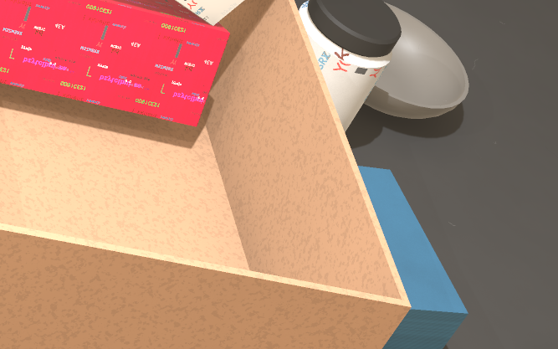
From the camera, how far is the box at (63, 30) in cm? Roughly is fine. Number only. 116
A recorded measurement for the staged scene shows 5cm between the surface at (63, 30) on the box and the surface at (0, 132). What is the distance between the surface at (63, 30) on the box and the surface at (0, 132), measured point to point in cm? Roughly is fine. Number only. 5
